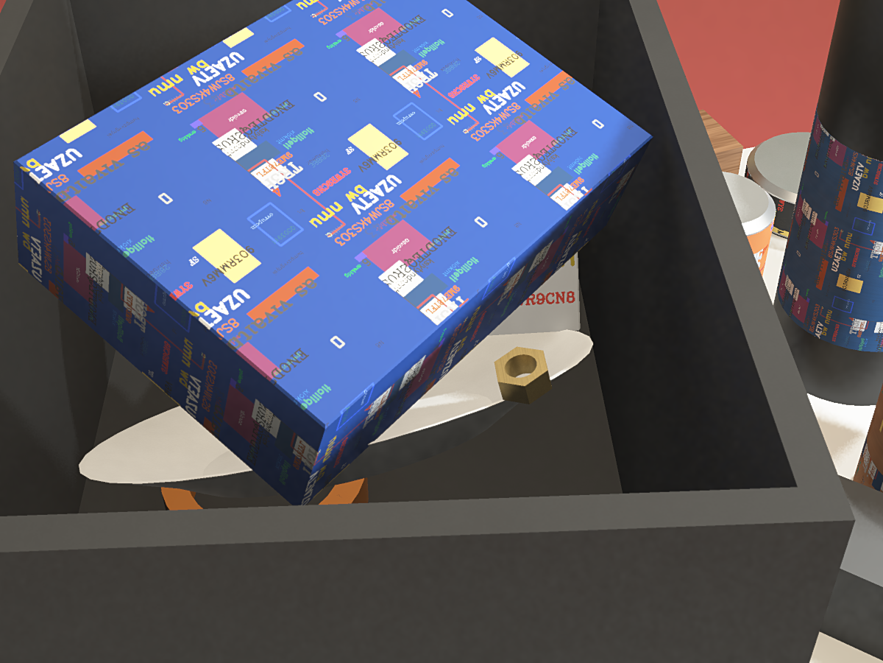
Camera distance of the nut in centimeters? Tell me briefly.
Roughly 48 cm from the viewpoint.
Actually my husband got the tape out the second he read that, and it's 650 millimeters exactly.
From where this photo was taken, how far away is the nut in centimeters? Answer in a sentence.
The depth is 65 cm.
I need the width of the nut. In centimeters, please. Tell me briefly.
2.6 cm
